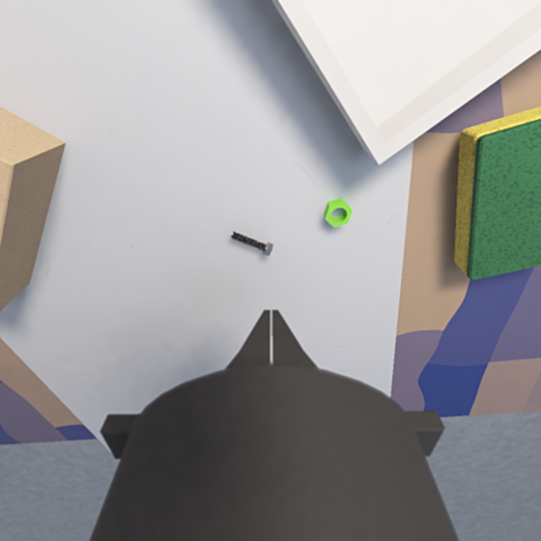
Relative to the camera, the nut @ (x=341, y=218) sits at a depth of 0.211 m.
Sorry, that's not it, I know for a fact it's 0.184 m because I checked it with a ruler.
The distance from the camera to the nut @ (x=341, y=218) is 0.184 m.
